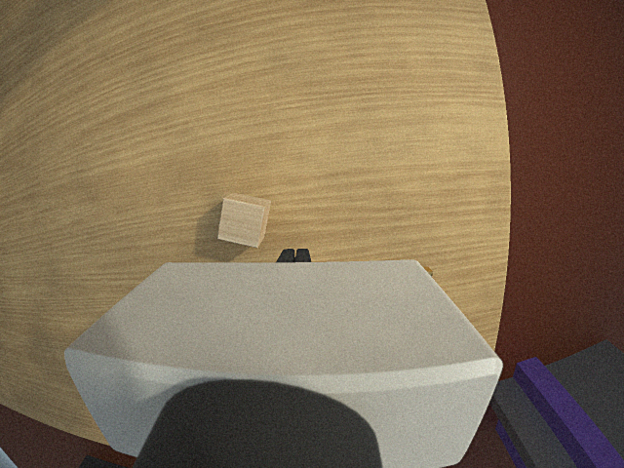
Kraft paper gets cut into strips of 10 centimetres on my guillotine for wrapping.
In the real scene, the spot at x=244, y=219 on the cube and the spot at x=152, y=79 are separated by 14 centimetres, point to point.
